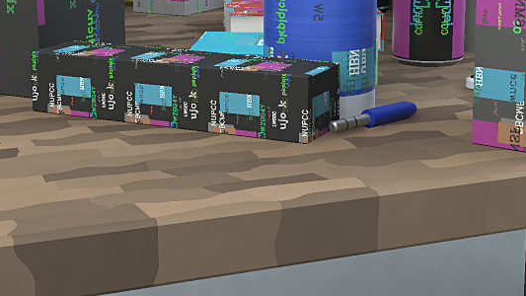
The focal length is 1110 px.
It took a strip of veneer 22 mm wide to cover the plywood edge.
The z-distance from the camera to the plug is 628 mm.
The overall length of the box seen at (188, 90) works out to 188 mm.
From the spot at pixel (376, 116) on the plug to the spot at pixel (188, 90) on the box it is 108 mm.
